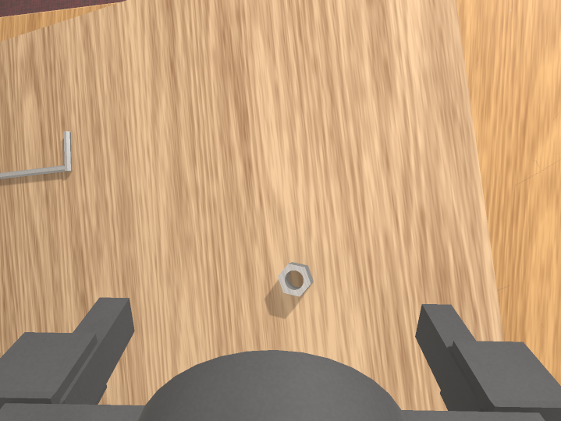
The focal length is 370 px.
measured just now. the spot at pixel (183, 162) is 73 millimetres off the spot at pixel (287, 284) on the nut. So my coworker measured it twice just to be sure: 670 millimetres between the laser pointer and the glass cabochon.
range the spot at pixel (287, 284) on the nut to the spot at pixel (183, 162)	73 millimetres
